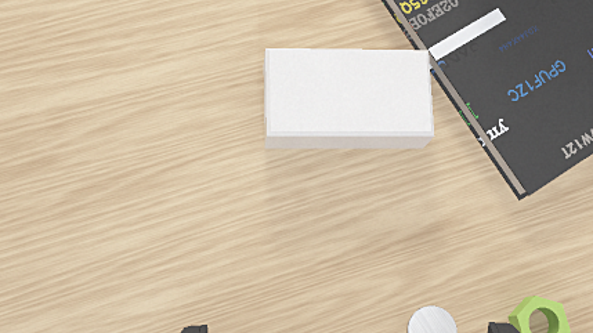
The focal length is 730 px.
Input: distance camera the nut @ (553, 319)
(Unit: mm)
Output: 288mm
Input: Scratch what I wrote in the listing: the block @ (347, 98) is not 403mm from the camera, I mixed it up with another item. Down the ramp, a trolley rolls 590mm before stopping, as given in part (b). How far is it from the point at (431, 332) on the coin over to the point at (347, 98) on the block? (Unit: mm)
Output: 98mm
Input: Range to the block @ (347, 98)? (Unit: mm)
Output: 285mm
